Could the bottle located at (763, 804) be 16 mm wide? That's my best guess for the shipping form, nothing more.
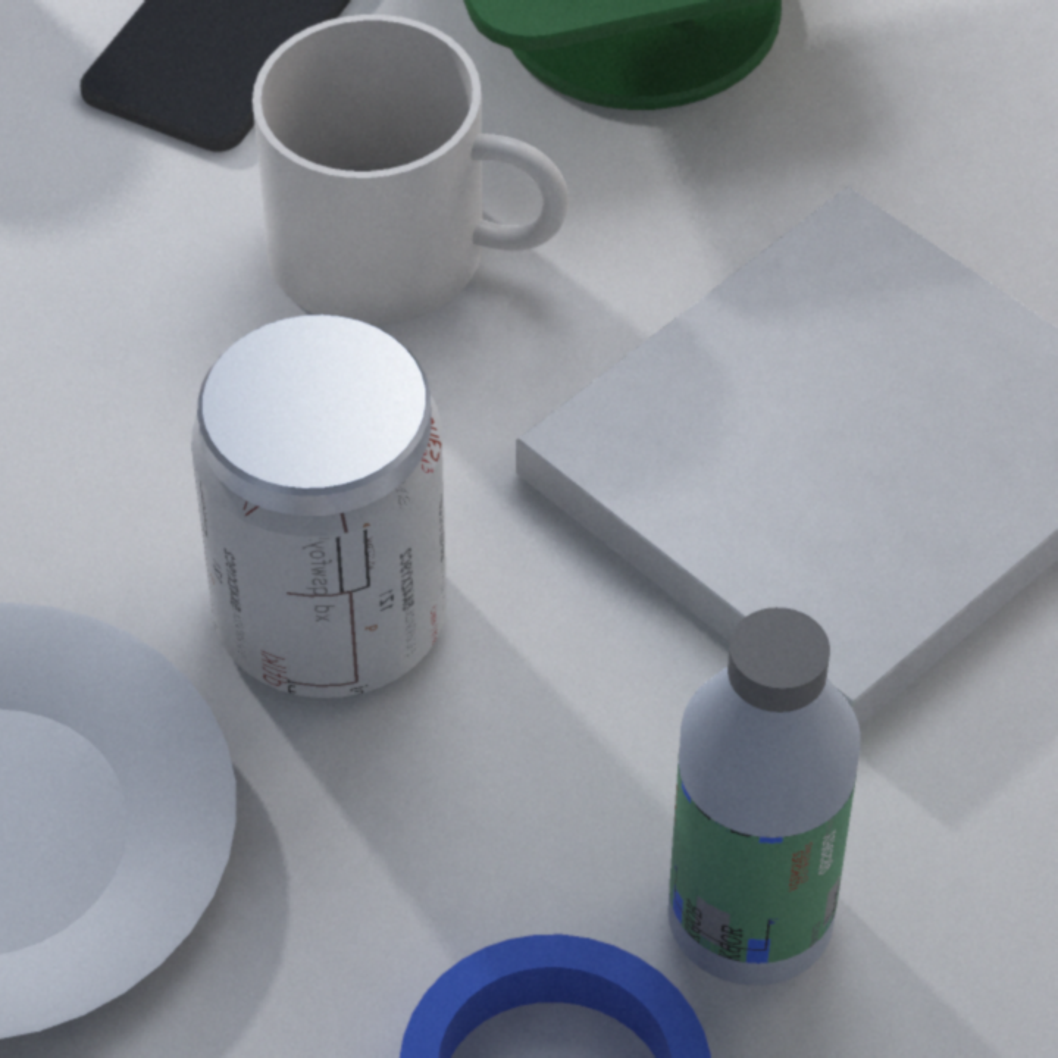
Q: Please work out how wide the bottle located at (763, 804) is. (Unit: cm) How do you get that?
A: Depth ≈ 103.1 cm
Endpoints: (677, 789), (851, 803)
Size in pixels = sqrt((851 - 677)^2 + (803 - 789)^2) = 175 px
Focal length ≈ 3280 px
Physical size = depth * size in pixels / focal length = 103.1 * 175 / 3280 = 5.5 cm
